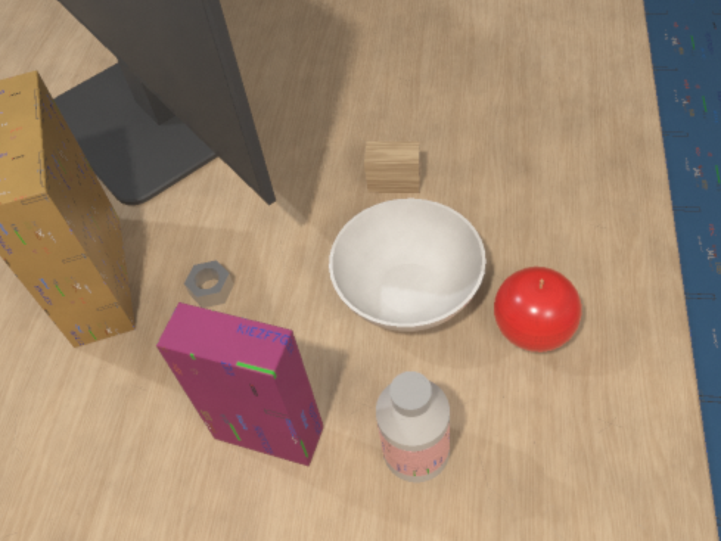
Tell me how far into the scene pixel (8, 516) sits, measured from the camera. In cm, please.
65.3
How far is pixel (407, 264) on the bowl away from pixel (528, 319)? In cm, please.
15.1
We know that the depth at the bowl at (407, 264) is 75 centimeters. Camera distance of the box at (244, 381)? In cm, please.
53.6
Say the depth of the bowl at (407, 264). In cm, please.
75
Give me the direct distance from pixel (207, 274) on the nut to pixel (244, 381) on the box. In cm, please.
24.4
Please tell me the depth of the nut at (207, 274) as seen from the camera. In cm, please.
75.9
